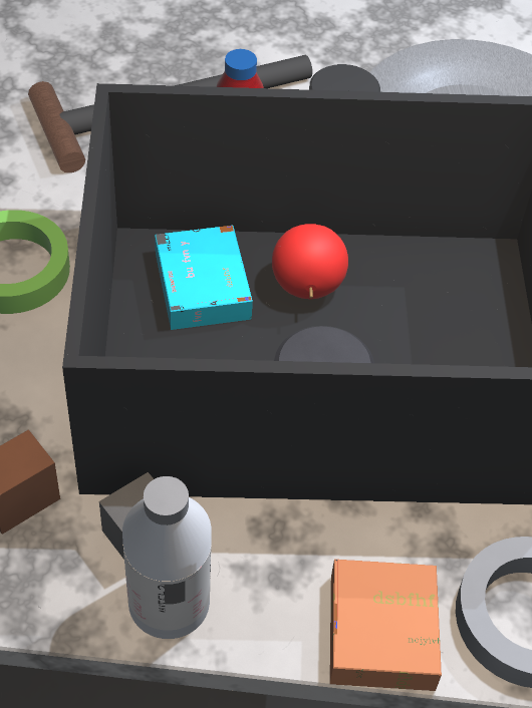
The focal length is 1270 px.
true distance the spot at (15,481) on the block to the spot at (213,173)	13.5 inches.
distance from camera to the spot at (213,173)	44.6 inches.
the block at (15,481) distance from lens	37.6 inches.
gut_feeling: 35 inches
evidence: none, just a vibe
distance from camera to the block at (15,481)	37.6 inches.
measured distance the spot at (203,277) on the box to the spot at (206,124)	5.3 inches.
